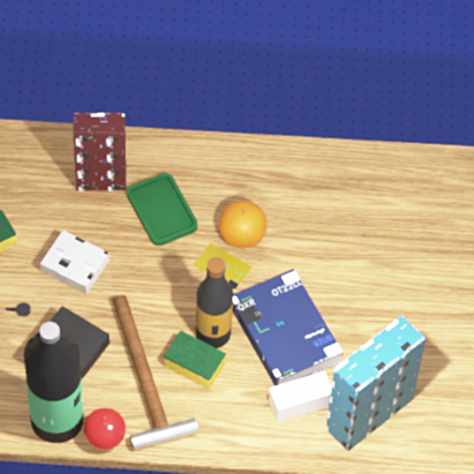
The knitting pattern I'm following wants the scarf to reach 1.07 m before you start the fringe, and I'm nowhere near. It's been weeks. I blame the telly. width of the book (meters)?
0.13
